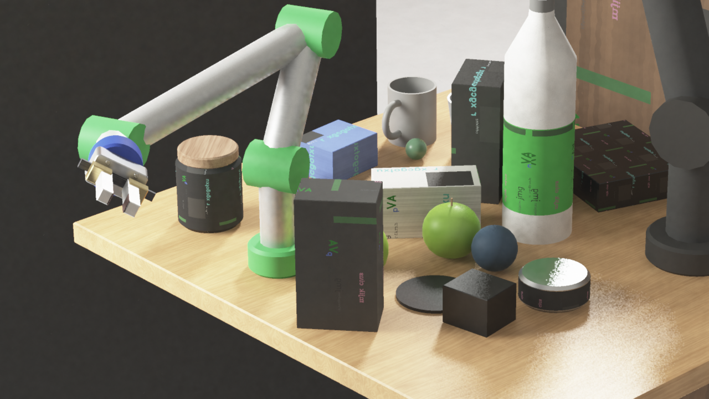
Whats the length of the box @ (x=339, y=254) 0.6 ft.
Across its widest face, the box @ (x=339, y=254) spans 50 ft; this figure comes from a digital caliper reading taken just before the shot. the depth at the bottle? 9.2 ft.
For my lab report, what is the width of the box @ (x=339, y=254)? About 0.3 ft, going by the photo. Is 50 ft a typo?
